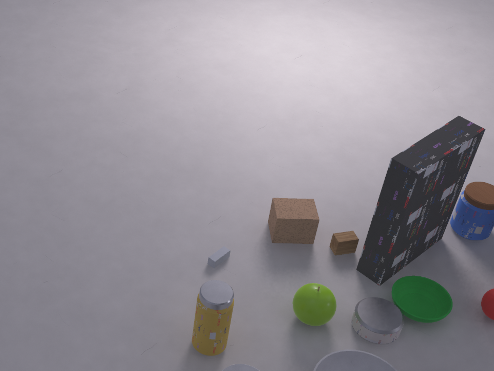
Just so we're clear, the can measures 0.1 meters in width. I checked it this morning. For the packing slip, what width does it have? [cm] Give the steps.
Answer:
Real span = 10.0 cm (your figure)
There's nothing to calculate: the width is 10.0 cm.
